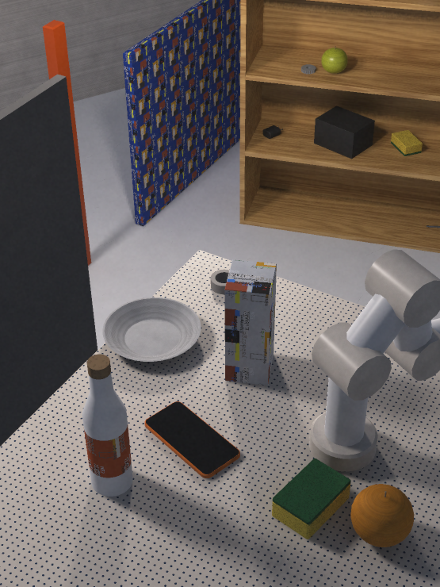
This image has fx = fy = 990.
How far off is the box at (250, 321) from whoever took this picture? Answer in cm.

approximately 149 centimeters

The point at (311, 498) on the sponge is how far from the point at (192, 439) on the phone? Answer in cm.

approximately 22 centimeters

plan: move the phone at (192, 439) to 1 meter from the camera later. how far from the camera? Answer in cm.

approximately 147 centimeters

